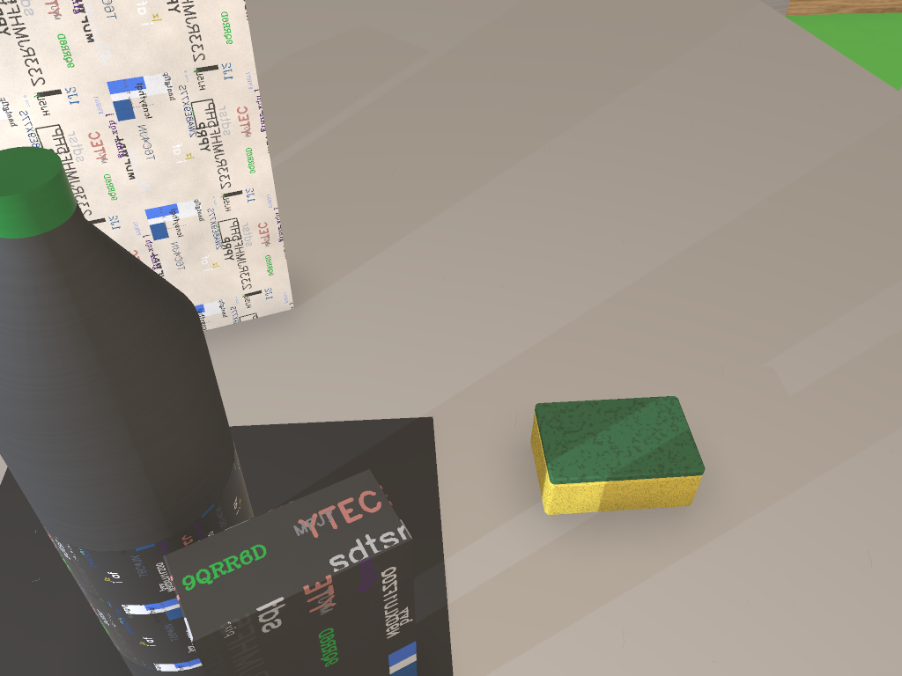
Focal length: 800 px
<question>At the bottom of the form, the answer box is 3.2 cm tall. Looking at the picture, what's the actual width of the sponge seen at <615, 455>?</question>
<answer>7.5 cm</answer>
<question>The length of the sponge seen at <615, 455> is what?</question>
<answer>10.6 cm</answer>
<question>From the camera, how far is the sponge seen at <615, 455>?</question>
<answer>51.9 cm</answer>
